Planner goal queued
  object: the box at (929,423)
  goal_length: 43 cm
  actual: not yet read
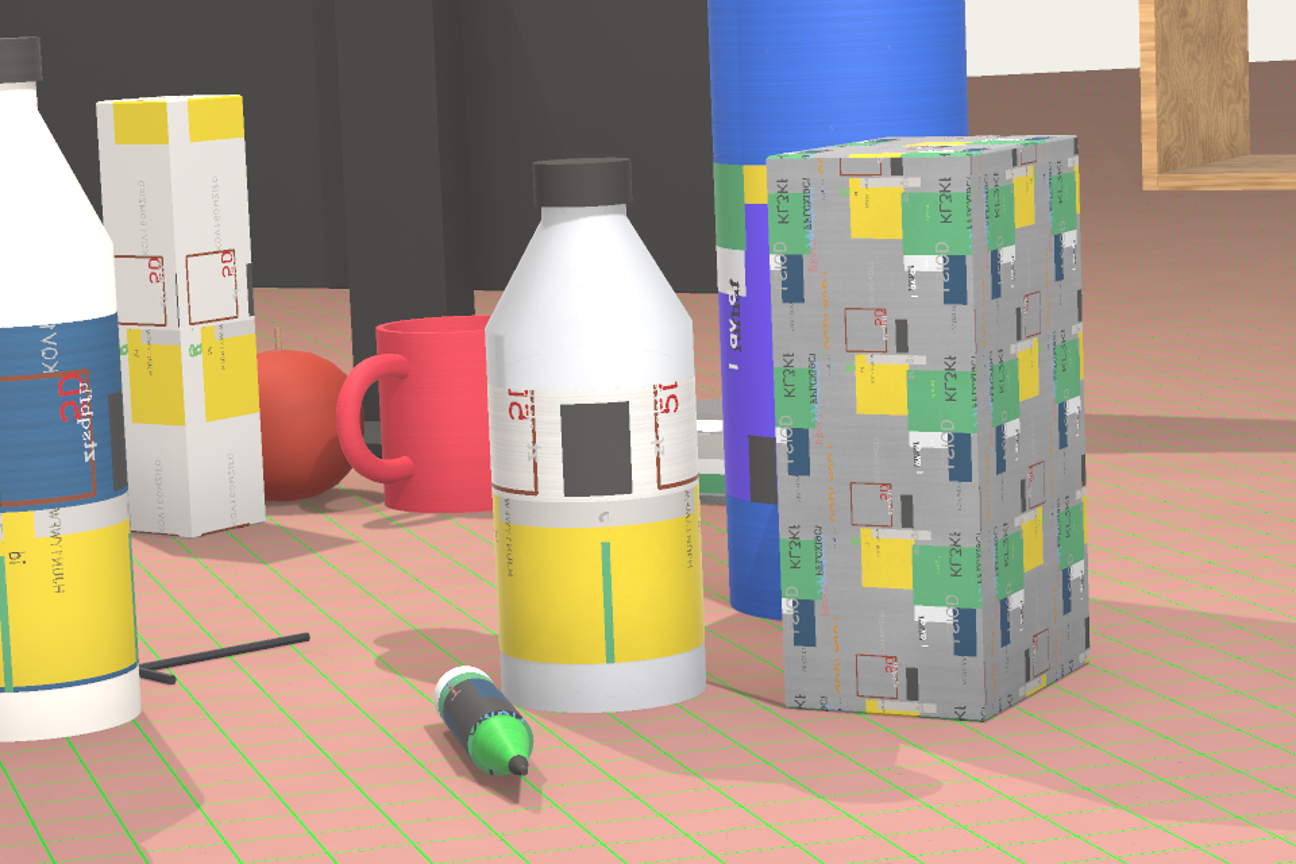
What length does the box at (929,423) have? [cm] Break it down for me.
Distance ≈ 102.7 cm
Endpoints: (922, 136), (935, 716)
Size in the image = √((935 − 922)² + (716 − 136)²) = 580 px
Focal length ≈ 3450 px
Actual size = distance × size in the image ÷ focal length = 102.7 × 580 ÷ 3450 = 17.3 cm
